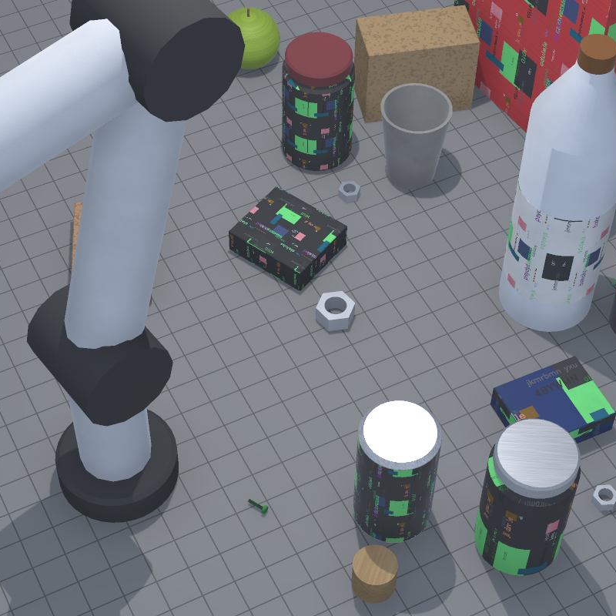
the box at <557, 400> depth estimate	1.3m
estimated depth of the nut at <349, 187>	1.5m
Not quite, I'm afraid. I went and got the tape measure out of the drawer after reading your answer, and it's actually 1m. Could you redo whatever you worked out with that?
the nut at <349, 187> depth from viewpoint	1m
